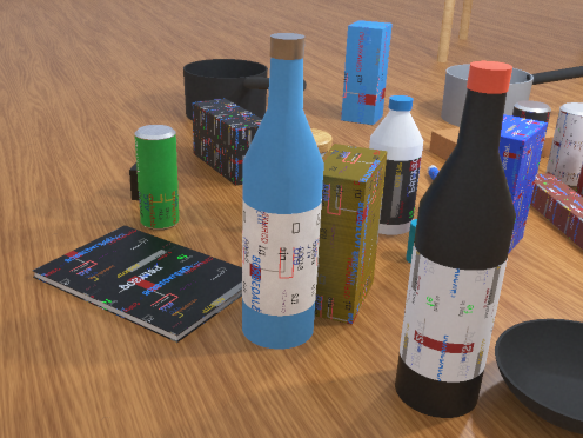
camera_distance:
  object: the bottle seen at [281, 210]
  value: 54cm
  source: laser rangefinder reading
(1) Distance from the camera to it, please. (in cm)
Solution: 54
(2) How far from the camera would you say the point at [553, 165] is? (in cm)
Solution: 97.3
